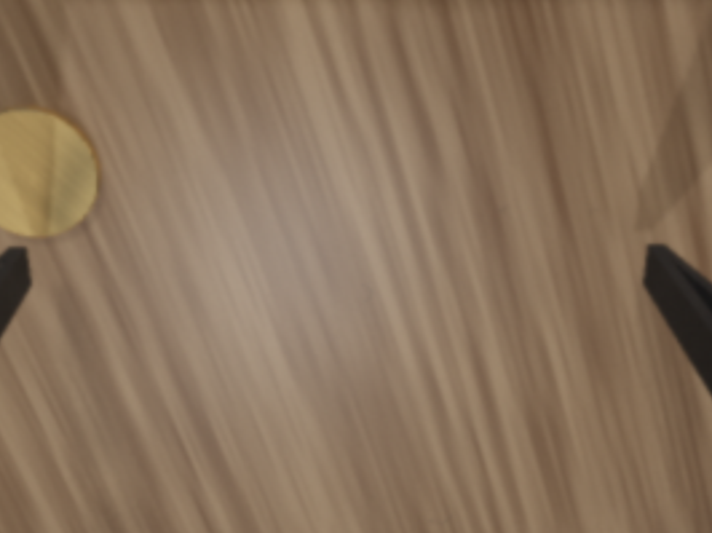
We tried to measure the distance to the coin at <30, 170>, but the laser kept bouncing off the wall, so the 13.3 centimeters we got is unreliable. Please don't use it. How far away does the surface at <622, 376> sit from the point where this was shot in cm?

14.8 cm

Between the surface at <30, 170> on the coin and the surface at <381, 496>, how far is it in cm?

7.8 cm

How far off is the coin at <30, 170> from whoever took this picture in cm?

12.9 cm

